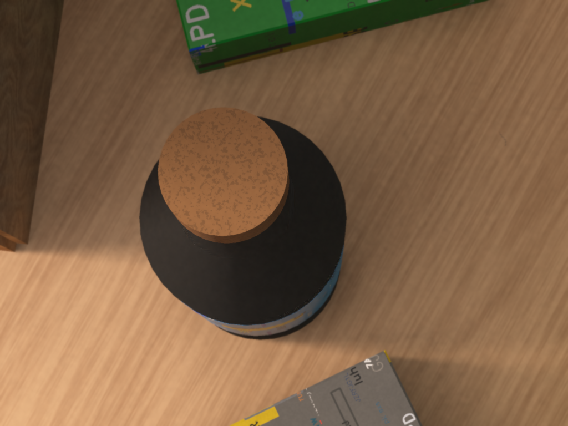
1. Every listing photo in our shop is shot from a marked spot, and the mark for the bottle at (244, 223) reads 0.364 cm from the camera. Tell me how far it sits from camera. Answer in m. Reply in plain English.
Roughly 0.364 meters. The 0.364 cm figure must have the wrong number or unit.
